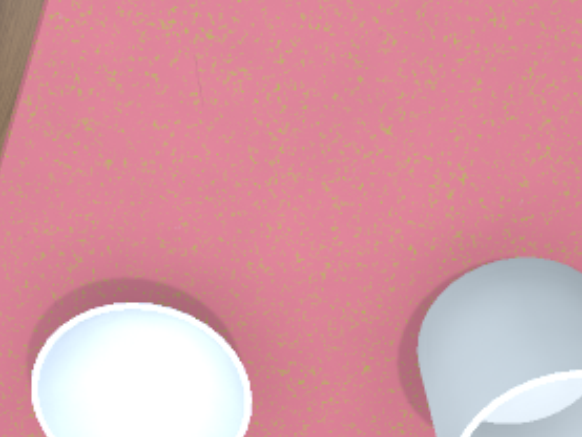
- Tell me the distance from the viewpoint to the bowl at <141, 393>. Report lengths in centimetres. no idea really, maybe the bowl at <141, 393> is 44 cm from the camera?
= 41.9
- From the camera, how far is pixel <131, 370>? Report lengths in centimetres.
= 41.4
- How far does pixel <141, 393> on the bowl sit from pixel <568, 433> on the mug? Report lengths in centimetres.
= 20
